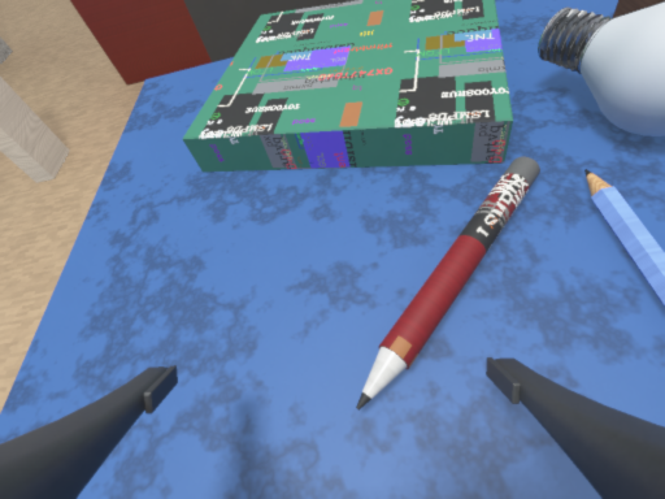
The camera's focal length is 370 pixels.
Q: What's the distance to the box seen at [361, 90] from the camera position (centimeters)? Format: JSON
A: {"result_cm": 21}
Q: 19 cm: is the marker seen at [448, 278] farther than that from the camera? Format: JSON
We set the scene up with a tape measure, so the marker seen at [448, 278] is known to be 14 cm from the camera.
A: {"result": false}
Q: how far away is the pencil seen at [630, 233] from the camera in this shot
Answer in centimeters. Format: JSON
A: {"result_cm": 14}
